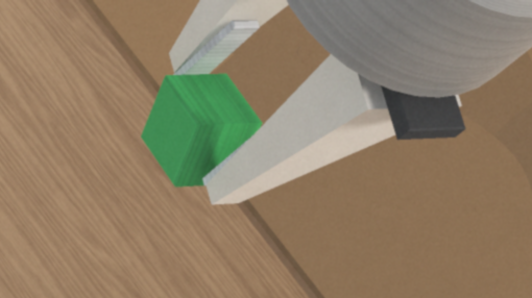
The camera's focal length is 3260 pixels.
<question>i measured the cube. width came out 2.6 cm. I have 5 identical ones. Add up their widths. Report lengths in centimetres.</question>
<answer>13 cm</answer>
